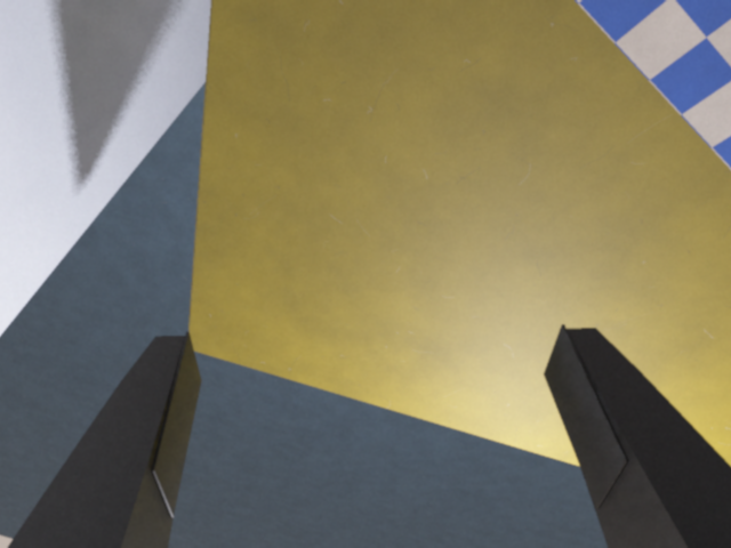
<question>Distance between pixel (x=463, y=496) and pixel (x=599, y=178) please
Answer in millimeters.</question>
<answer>Around 2103 millimetres.</answer>
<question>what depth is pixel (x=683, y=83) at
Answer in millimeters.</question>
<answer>Around 322 millimetres.</answer>
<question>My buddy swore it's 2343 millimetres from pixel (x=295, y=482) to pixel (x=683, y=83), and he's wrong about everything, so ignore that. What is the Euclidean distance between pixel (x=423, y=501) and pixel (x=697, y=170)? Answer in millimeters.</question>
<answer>Around 2213 millimetres.</answer>
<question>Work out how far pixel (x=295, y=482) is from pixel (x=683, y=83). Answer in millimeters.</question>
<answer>Around 2358 millimetres.</answer>
